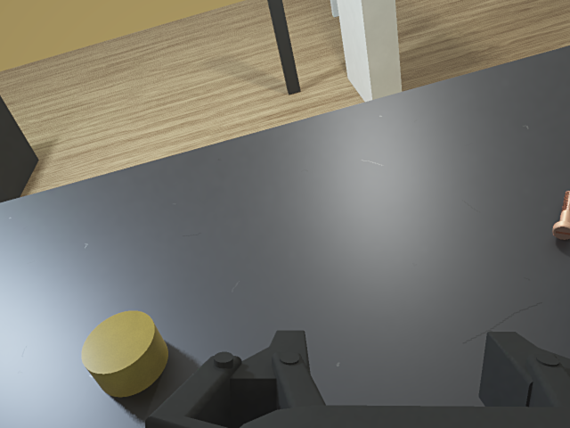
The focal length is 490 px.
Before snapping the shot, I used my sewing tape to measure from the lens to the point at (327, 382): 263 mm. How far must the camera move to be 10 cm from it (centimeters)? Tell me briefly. Going by the figure you gave, it's 16.3 cm.
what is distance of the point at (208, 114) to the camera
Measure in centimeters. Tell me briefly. 258.1 cm.
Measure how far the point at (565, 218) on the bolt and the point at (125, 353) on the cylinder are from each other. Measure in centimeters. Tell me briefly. Straight line: 27.7 cm.
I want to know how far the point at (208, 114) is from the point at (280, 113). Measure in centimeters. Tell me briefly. It comes to 42.1 cm.
